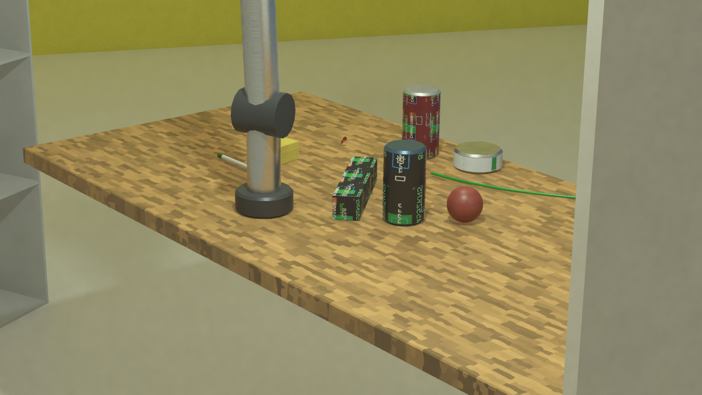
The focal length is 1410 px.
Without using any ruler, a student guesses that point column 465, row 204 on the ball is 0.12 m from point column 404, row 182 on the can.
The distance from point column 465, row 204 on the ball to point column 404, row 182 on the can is 0.1 m.
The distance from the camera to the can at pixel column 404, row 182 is 2.15 m.
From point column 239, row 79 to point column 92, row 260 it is 1.88 m.
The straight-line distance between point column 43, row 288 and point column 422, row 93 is 1.34 m.
